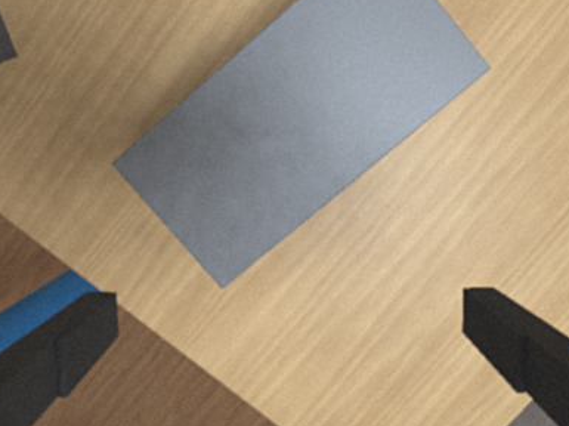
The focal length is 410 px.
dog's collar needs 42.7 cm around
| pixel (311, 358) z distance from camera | 26.4 cm. |
